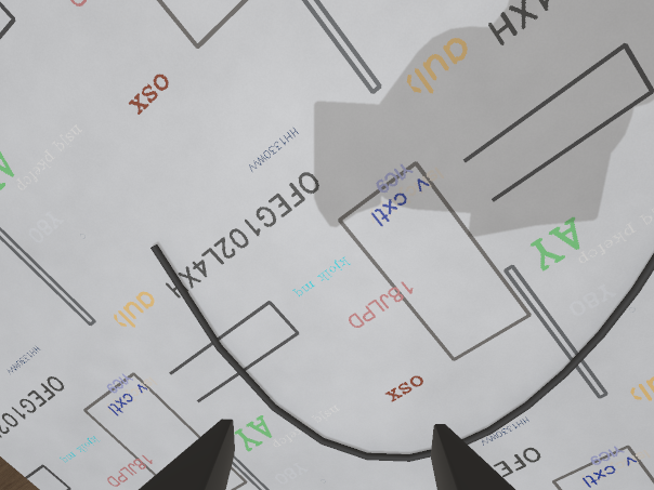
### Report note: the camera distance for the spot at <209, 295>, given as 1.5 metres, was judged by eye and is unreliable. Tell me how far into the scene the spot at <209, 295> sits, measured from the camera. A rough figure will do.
0.27 metres

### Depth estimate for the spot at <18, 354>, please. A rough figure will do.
0.3 metres

